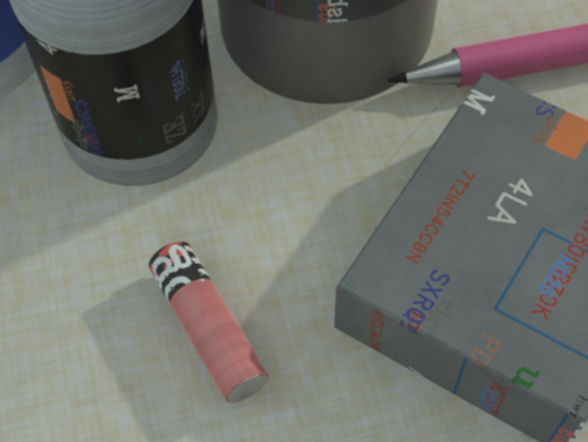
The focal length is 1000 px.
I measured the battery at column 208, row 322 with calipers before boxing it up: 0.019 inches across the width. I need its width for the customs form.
0.019 inches can't be right. It looks like about 0.5 inches.
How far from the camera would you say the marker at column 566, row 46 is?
13.1 inches
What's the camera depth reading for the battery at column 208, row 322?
11.2 inches
